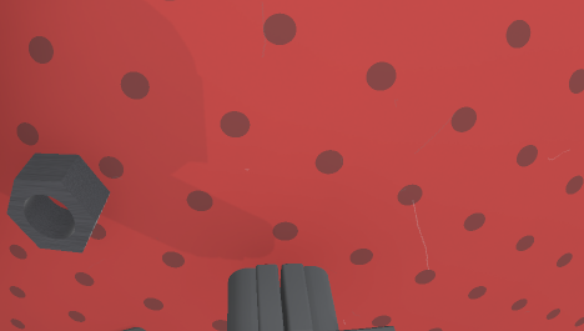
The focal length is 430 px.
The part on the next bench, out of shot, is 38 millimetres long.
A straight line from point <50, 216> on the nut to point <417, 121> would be 109 millimetres long.
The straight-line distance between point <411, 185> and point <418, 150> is 12 millimetres.
